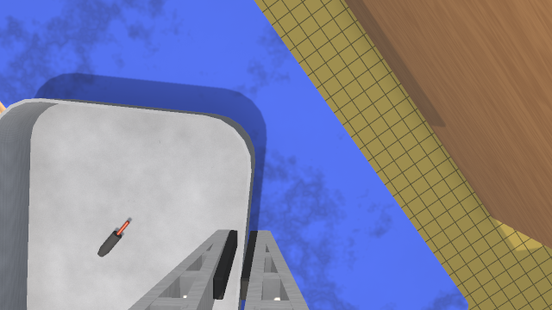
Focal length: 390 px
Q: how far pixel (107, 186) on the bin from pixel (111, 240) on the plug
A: Roughly 55 millimetres
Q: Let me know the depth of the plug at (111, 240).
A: Roughly 400 millimetres
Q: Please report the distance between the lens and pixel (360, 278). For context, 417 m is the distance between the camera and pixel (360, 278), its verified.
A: About 417 millimetres, going by the photo. Is 417 m a typo?
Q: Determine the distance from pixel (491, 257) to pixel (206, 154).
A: Roughly 1072 millimetres
